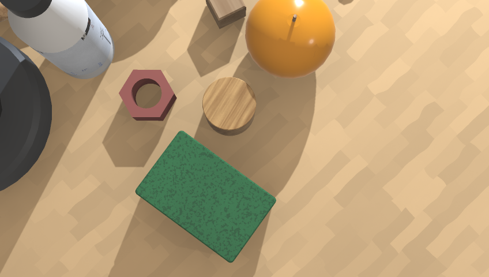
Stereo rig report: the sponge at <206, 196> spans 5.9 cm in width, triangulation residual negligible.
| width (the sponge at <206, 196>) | 5.9 cm. |
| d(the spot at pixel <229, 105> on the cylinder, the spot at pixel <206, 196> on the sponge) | 7.1 cm. |
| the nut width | 3.8 cm. |
